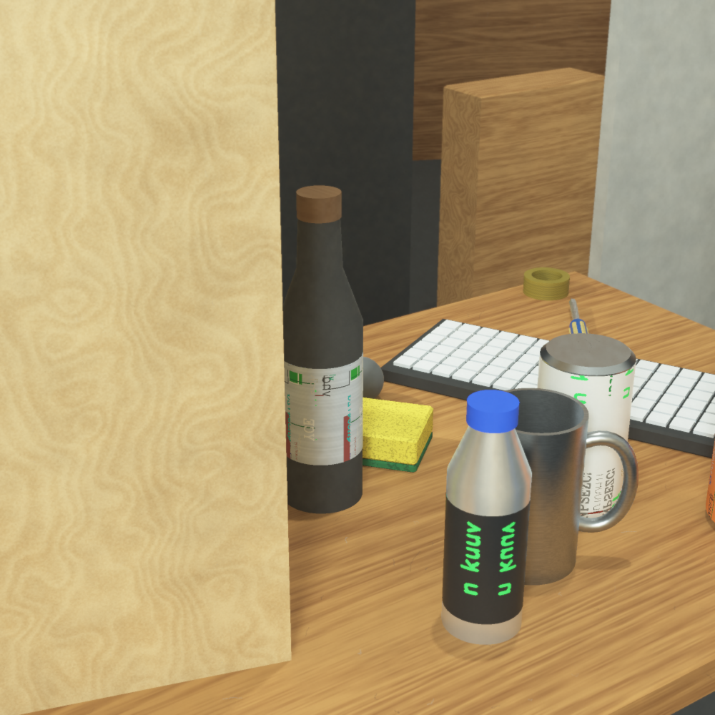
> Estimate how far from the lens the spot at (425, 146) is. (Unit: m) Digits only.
4.038
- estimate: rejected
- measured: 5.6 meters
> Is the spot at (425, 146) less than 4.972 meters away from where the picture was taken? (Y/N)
N
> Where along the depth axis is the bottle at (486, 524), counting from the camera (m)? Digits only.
0.98
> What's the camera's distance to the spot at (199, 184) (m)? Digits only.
0.825
